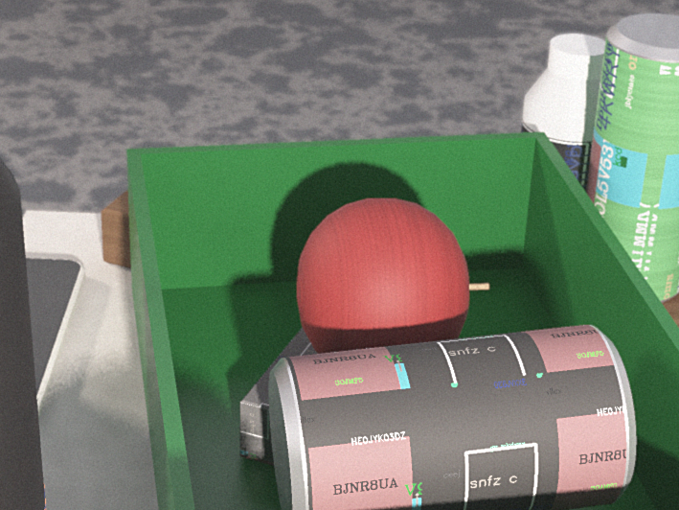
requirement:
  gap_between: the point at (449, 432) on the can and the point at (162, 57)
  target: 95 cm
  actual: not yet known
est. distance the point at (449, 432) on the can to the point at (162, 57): 265 cm.
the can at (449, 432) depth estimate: 52 cm.
